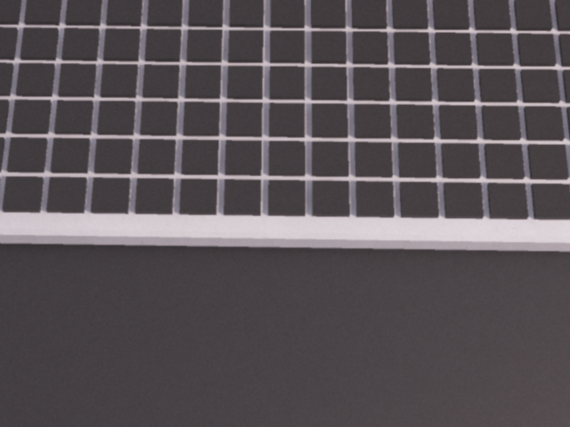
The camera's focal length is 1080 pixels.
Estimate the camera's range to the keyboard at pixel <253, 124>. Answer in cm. 47.8 centimeters.
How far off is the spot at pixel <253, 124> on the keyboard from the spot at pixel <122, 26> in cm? 8.1 centimeters.
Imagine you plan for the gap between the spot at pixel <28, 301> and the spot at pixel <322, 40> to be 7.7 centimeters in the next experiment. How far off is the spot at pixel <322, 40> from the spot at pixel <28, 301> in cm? 17.7 centimeters.
